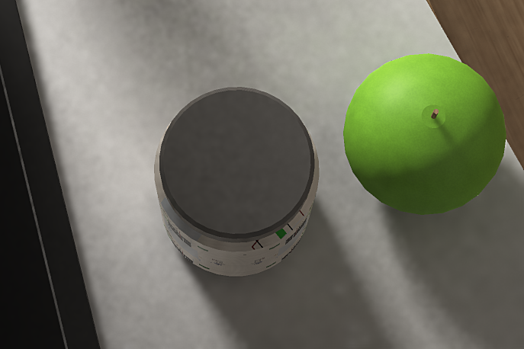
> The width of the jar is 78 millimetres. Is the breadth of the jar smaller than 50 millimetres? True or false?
false
